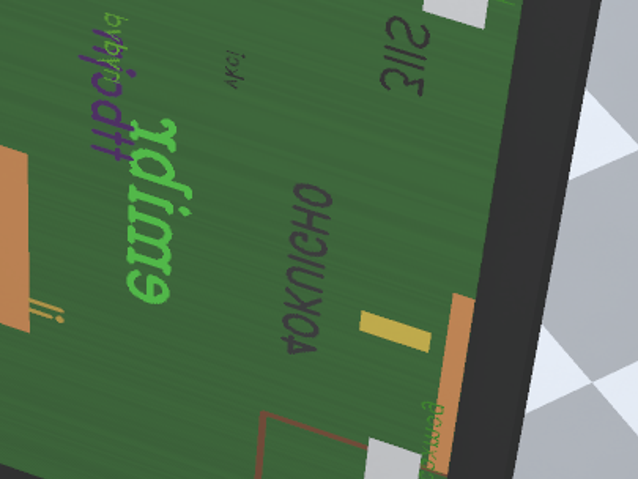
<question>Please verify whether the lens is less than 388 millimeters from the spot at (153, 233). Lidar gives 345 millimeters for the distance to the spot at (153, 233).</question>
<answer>Yep.</answer>
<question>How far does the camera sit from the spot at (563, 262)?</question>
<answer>Roughly 561 millimeters.</answer>
